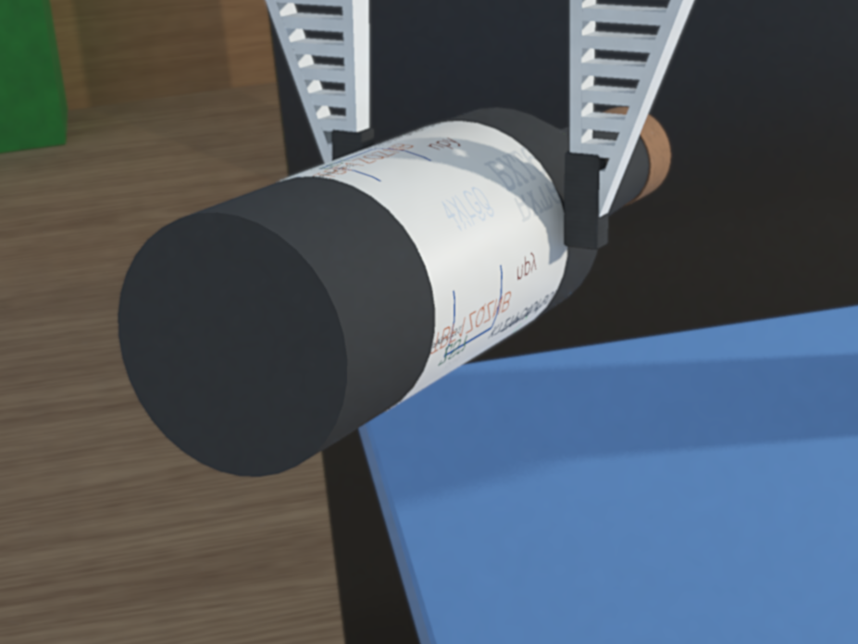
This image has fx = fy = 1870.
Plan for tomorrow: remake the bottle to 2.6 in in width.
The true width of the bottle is 2.3 in.
